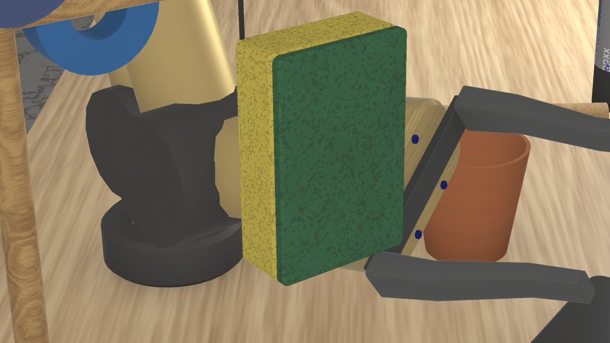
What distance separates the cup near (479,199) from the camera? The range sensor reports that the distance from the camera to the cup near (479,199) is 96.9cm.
96.9cm

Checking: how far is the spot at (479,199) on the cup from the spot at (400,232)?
35.4cm

